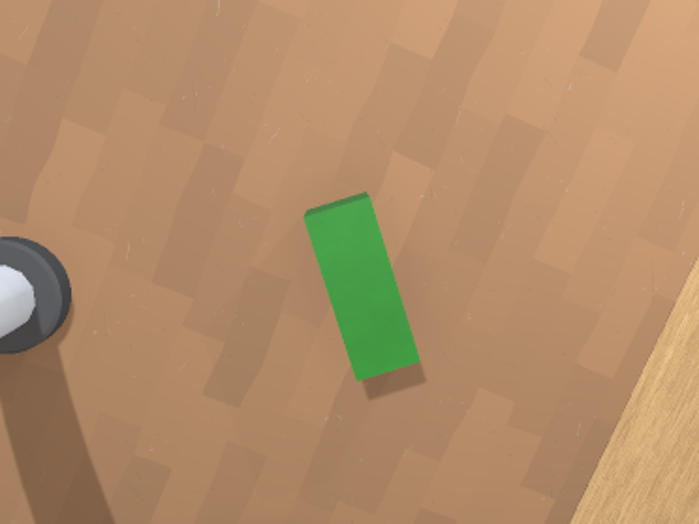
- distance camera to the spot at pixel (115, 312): 48.5cm
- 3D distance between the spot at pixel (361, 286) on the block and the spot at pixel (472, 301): 11.1cm
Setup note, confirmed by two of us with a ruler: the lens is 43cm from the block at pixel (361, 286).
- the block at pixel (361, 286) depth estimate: 43cm
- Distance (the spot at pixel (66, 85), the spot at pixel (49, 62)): 2cm
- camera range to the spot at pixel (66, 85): 45cm
